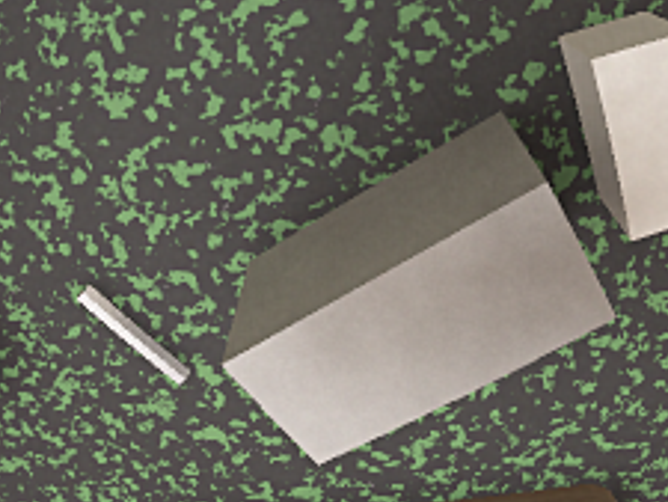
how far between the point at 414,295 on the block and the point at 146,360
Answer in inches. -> 5.1 in
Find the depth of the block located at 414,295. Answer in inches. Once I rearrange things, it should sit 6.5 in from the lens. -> 6.7 in
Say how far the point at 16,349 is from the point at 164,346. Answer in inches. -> 2.5 in
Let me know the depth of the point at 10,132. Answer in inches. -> 8.3 in
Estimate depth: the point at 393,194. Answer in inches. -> 8 in
